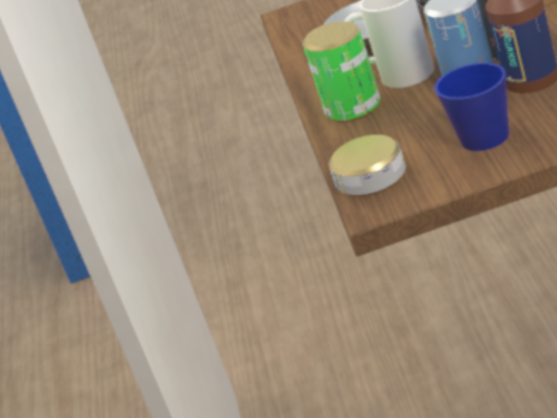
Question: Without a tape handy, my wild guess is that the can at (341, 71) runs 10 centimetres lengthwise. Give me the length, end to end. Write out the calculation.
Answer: Depth ≈ 174.2 cm
Edges: (327, 25), (357, 118)
Apparent span = √((357 - 327)² + (118 - 25)²) = 98 px
Focal length ≈ 1380 px
Real span = depth · apparent span / focal length = 174.2 · 98 / 1380 = 12.4 cm
